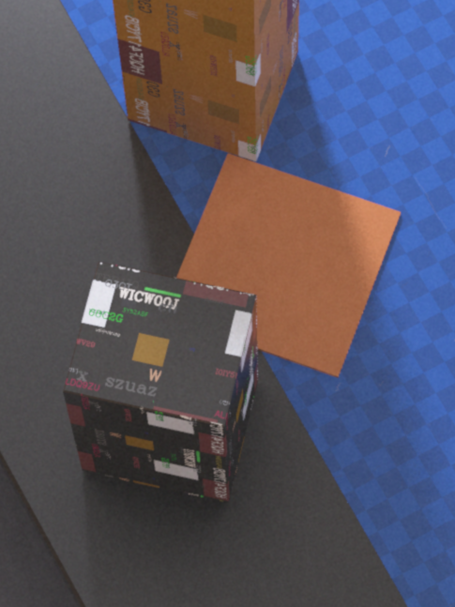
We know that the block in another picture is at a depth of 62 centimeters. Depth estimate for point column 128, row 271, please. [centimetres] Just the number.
118.3

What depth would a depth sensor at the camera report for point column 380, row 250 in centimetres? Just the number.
132.1

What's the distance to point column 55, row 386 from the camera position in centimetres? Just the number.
130.1

